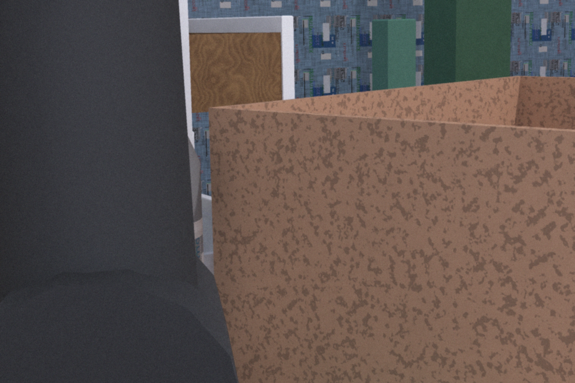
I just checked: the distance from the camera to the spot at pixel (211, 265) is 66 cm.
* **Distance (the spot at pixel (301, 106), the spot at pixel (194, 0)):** 244 cm.
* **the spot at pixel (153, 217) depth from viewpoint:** 29 cm.
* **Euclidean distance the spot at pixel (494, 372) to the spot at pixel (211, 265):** 29 cm.
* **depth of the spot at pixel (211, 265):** 66 cm.
